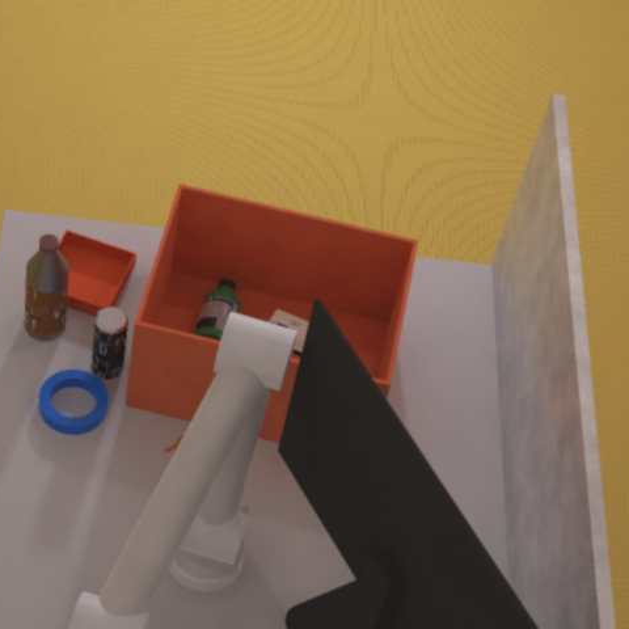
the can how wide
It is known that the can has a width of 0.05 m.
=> 0.05 m
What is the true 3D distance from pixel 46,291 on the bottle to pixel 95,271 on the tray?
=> 0.21 m
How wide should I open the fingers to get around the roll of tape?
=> 0.11 m
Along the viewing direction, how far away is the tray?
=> 2.94 m
